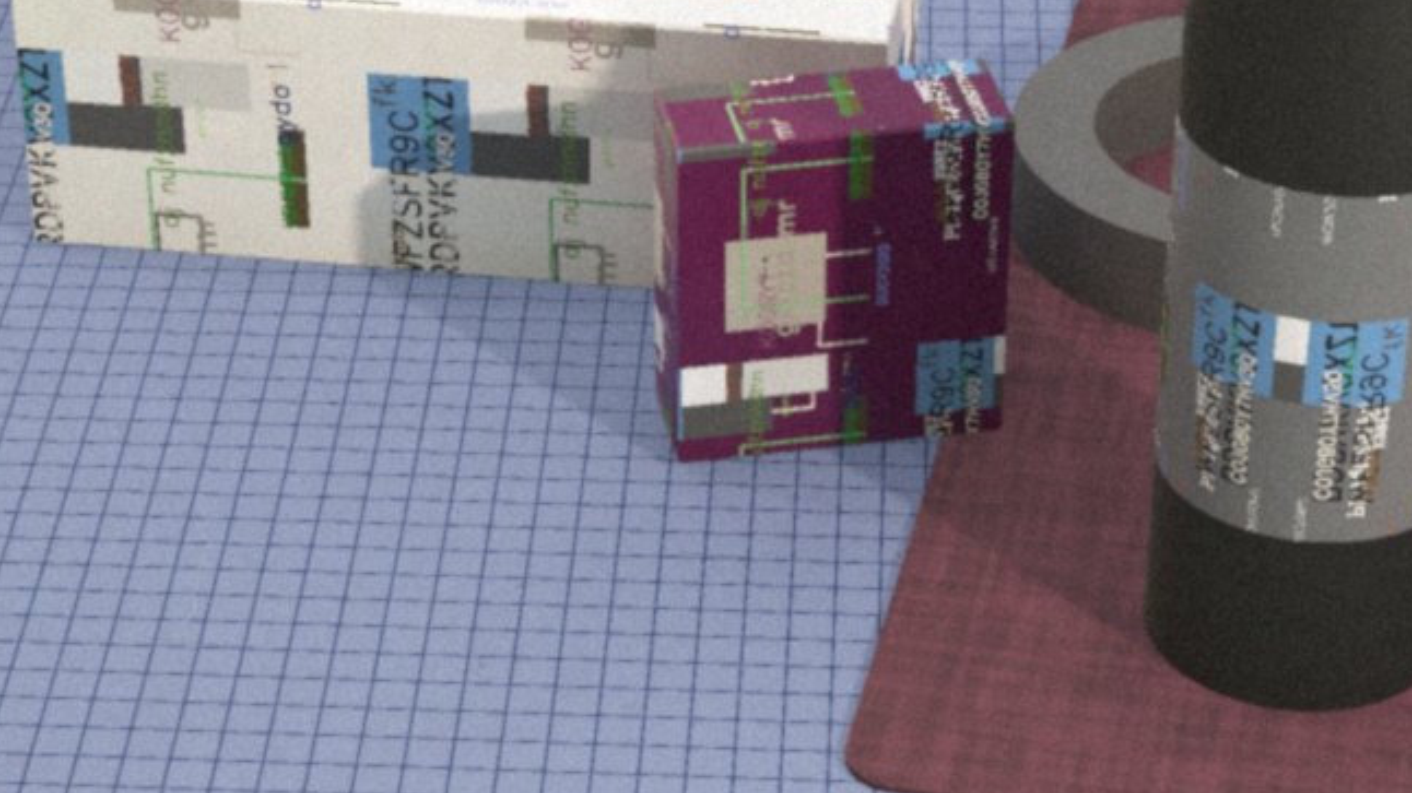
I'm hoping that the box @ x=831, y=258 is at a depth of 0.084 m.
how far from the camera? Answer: 0.866 m
